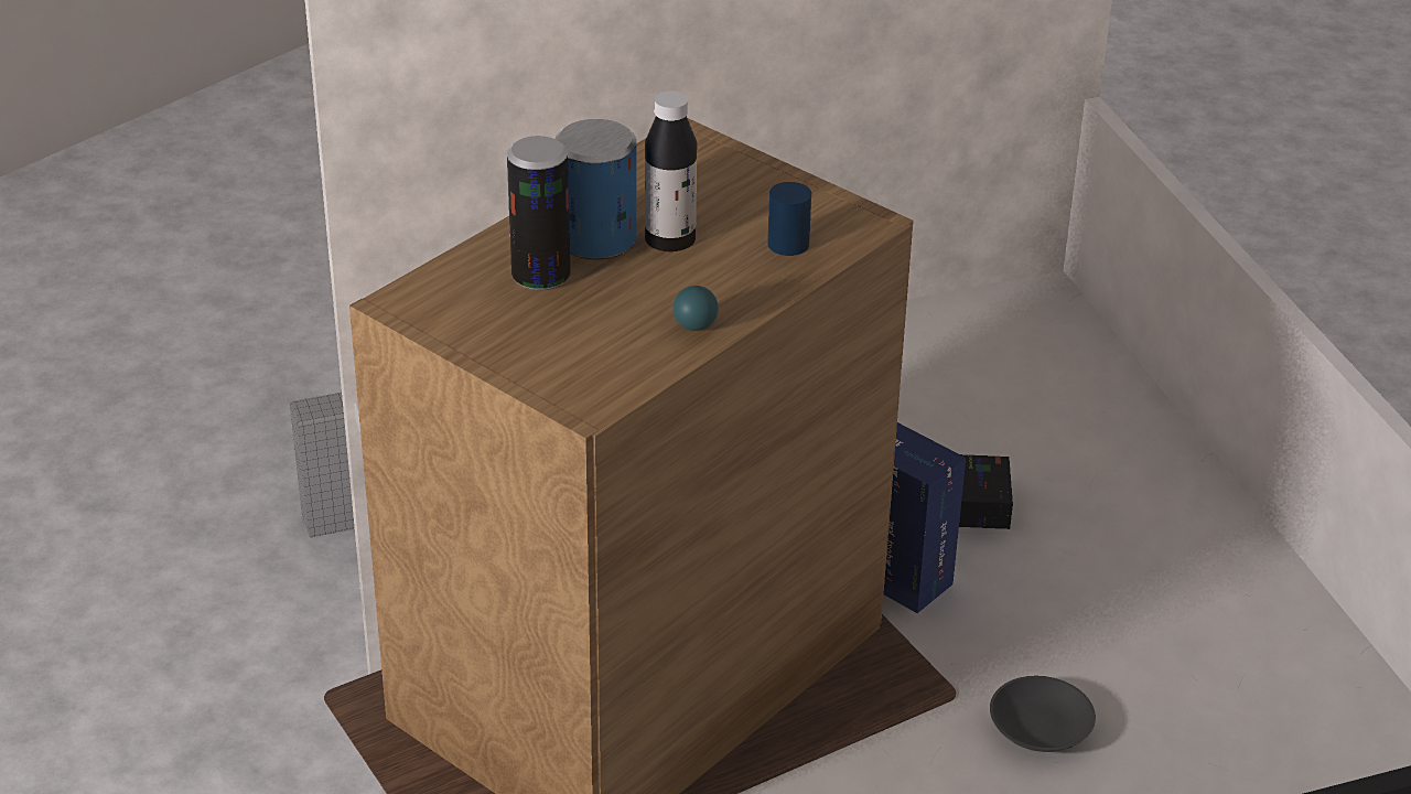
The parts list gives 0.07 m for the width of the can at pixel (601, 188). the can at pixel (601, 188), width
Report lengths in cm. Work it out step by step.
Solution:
Physical size = 7.0 cm (your figure)
There's nothing to calculate: the width is 7.0 cm.
